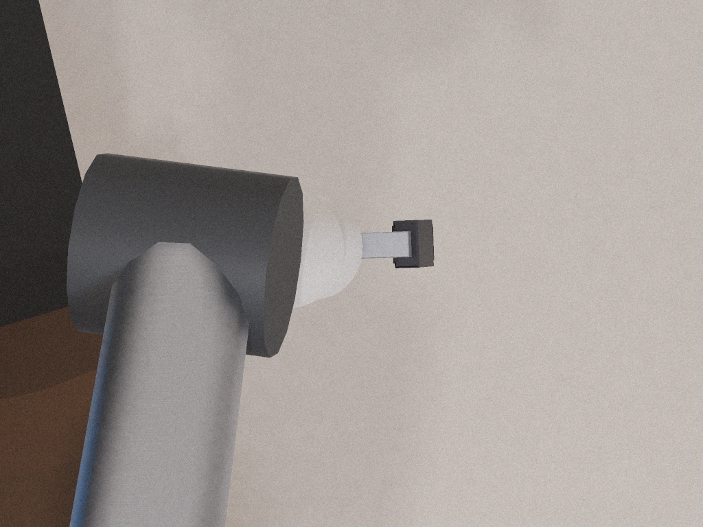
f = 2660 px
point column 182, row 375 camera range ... 1.2m
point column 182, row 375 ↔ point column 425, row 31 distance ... 1.7m
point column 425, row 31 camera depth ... 2.9m
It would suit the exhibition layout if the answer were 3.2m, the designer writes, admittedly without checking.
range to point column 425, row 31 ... 2.9m
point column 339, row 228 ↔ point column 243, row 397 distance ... 1.2m
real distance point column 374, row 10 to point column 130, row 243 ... 1.7m
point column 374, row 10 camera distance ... 2.9m
